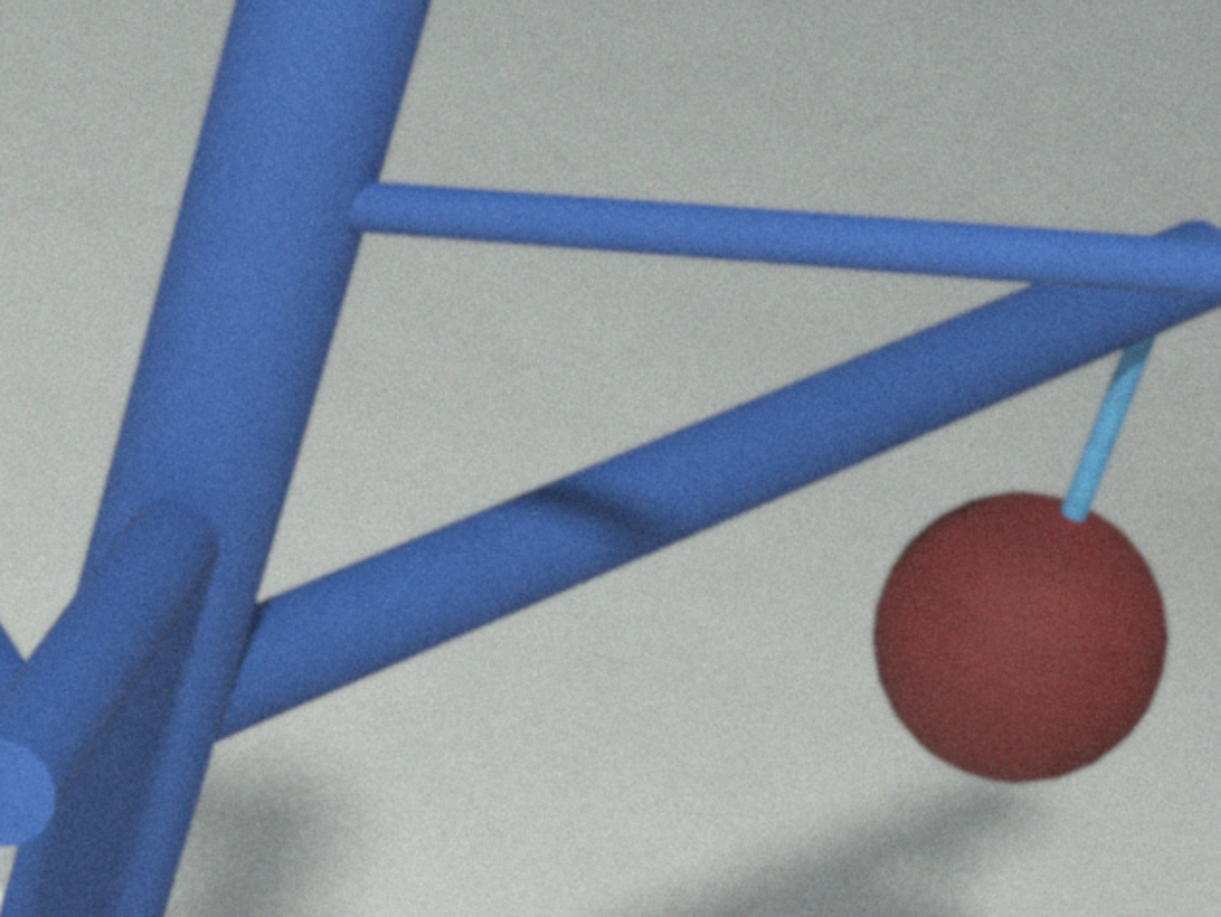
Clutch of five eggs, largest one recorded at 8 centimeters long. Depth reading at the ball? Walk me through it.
True size ≈ 3.9 cm
Edges: (885, 580), (1154, 695)
Size in the image = √((1154 - 885)² + (695 - 580)²) = 293 px
Focal length ≈ 4220 px
Distance from the camera = focal length · true size / size in the image = 4220 · 3.9 / 293 = 56.2 cm
